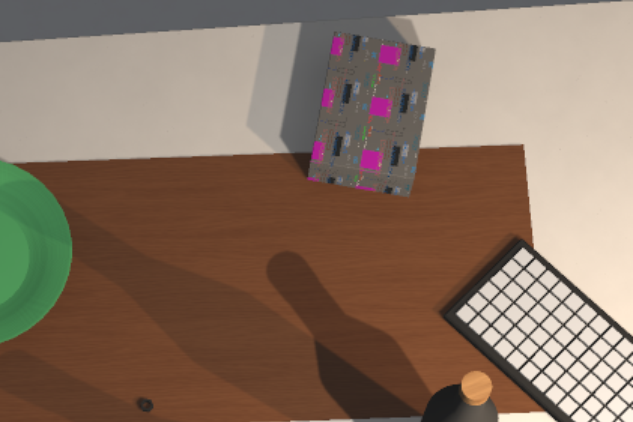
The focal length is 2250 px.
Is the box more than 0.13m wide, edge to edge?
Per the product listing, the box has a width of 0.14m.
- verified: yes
yes

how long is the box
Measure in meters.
~0.21m

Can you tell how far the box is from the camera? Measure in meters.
~3.05m

